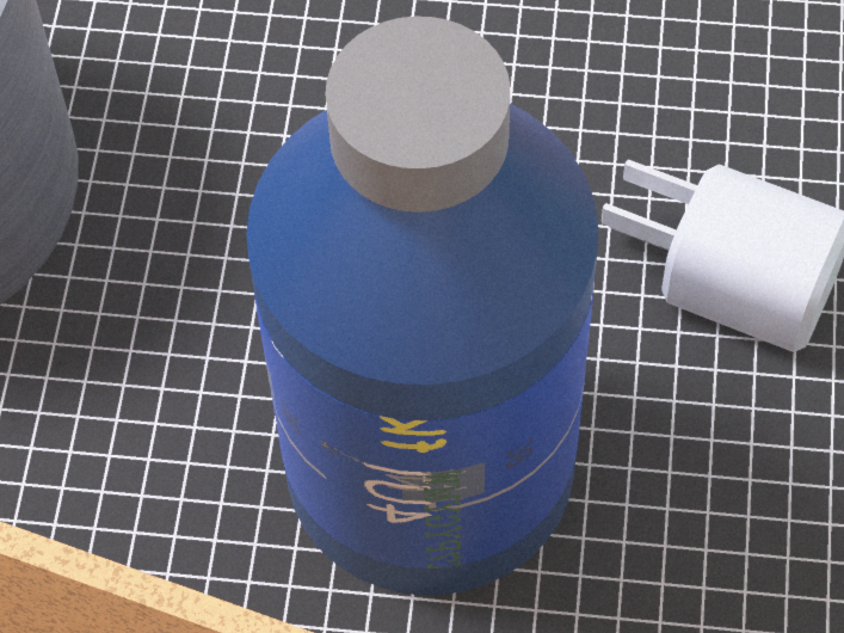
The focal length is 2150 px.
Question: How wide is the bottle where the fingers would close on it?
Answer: Maybe 6 centimeters.

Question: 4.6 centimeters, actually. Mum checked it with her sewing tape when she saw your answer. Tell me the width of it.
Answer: 4.6 centimeters

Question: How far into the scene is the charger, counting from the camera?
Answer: 35.3 centimeters from the camera.

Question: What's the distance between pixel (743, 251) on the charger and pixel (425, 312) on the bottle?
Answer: Straight line: 9.2 centimeters.

